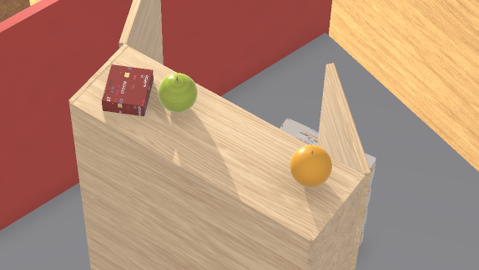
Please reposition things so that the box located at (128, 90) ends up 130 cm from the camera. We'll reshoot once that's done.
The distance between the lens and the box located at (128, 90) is 230 cm.
